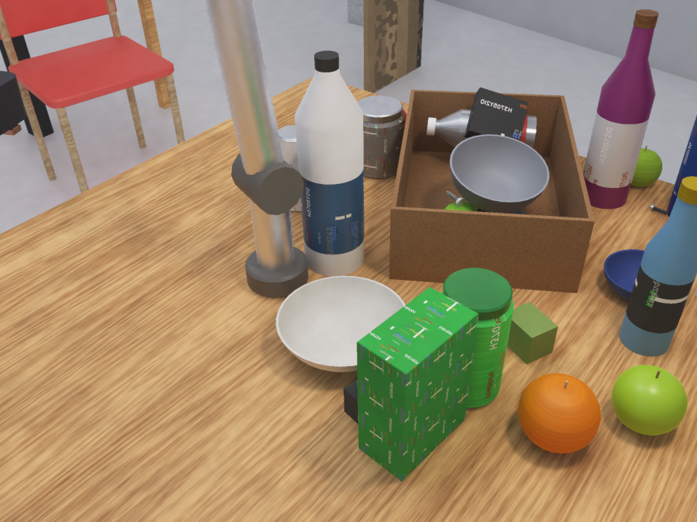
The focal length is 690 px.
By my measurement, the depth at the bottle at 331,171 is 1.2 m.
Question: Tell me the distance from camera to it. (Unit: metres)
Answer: 1.2 m

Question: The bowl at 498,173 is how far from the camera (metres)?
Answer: 1.465 m

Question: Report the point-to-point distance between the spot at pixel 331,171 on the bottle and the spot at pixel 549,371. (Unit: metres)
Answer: 0.501 m

